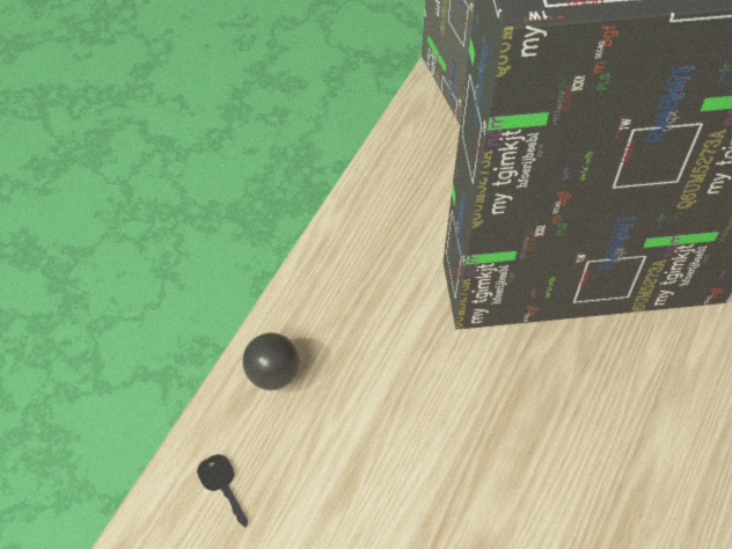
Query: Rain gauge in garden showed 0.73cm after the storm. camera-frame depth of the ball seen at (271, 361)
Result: ~68cm
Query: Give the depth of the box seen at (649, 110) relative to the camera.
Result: ~56cm
